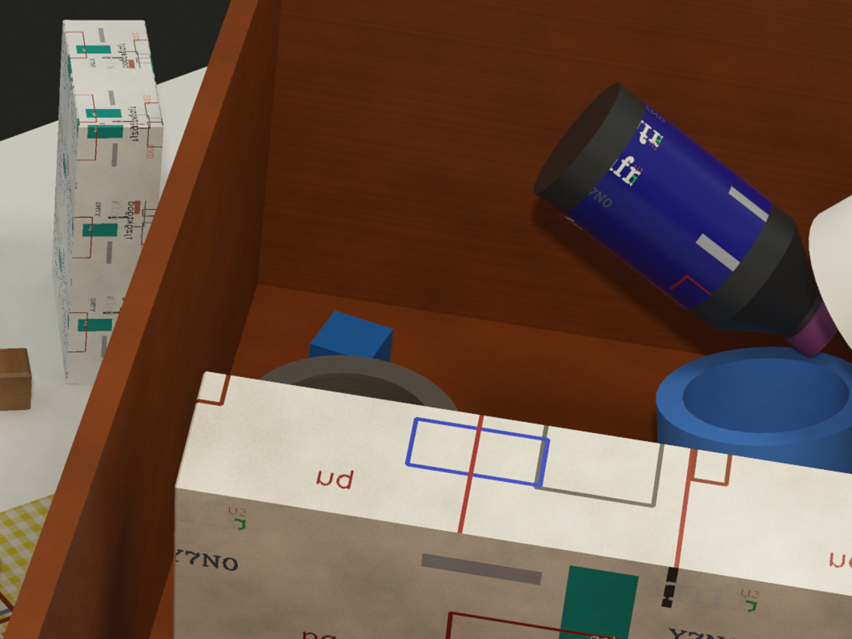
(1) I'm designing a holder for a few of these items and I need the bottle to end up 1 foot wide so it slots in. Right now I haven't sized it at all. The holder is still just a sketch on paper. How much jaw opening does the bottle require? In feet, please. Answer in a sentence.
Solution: The bottle measures 0.2 feet across.
